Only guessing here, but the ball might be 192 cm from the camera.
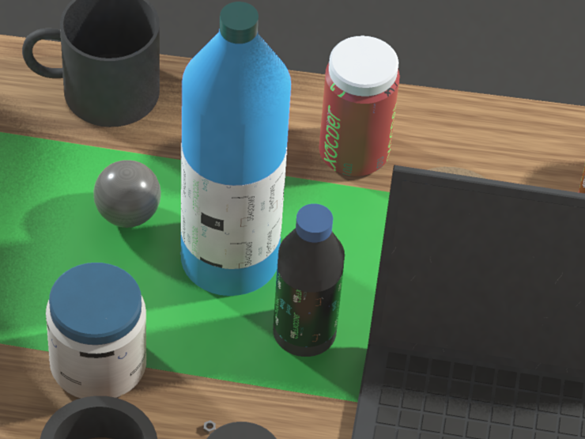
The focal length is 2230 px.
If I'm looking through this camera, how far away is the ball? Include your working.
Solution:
True size ≈ 5.9 cm
Edges: (93, 193), (160, 193)
Size in the image = 160 - 93 = 67 px
Depth = focal length · true size / size in the image = 2230 · 5.9 / 67 = 196.4 cm
